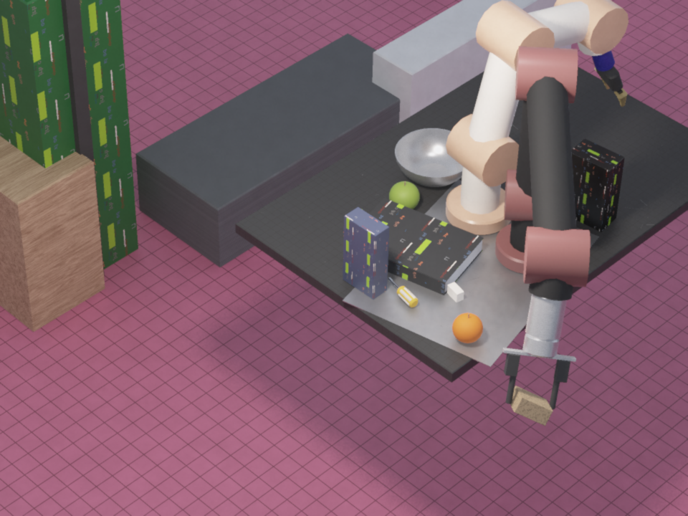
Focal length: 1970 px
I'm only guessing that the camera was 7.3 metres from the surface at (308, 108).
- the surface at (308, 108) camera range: 5.36 metres.
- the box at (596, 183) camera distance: 4.06 metres.
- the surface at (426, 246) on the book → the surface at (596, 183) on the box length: 0.38 metres.
